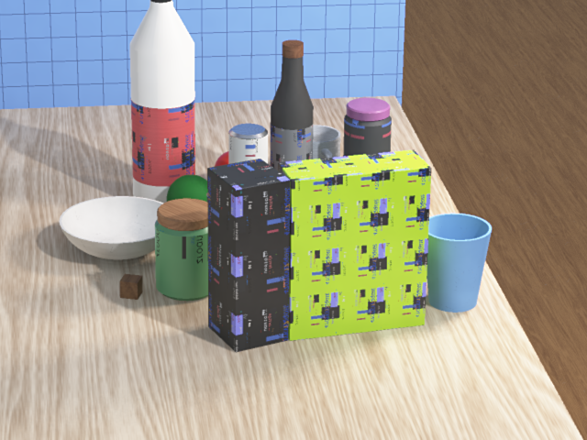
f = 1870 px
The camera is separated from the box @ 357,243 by 2.22 metres.
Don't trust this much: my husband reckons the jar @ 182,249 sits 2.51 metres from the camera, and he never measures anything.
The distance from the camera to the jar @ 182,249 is 2.31 metres.
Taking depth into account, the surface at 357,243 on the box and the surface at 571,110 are 2.68 metres apart.
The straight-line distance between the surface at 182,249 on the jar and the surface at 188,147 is 0.3 metres.
